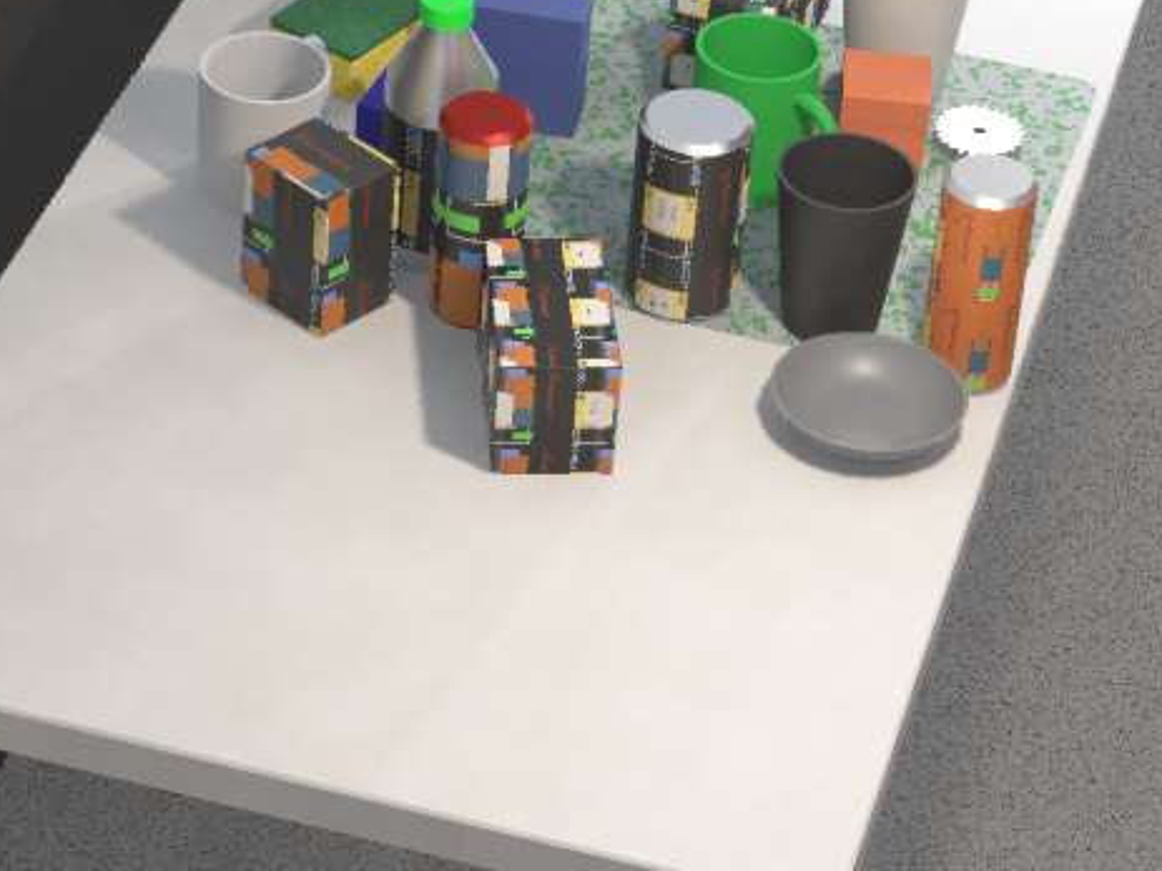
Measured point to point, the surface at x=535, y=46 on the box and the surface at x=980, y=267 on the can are 0.35m apart.
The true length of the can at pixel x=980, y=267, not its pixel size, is 0.13m.
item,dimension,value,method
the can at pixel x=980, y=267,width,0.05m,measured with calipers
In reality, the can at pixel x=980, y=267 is 0.05m wide.
